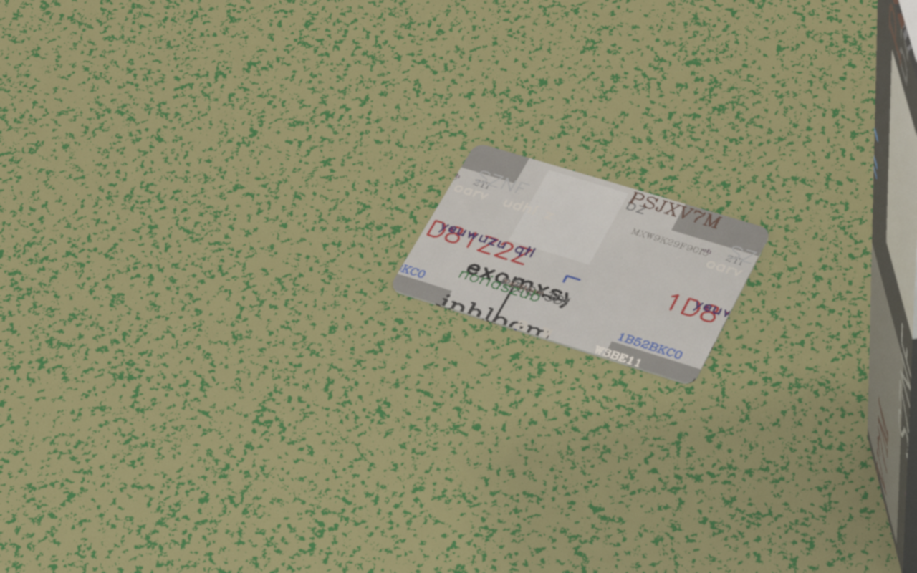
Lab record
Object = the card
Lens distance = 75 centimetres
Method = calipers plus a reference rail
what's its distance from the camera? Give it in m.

0.75 m

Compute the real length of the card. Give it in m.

0.086 m

